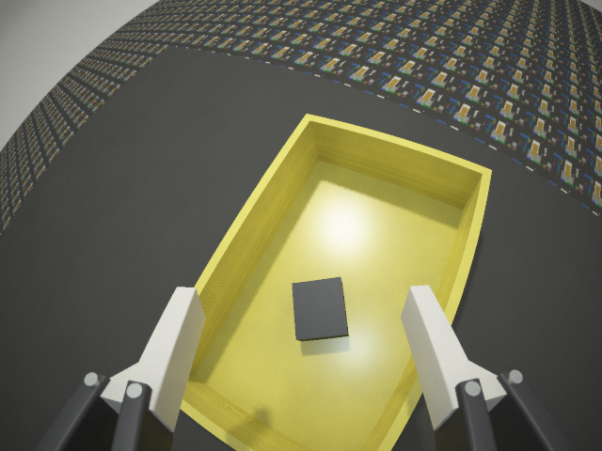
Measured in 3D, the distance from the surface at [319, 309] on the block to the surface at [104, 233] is 0.23 m.
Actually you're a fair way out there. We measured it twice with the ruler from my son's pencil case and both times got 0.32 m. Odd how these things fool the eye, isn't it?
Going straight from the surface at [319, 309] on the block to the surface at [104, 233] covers 0.32 m.
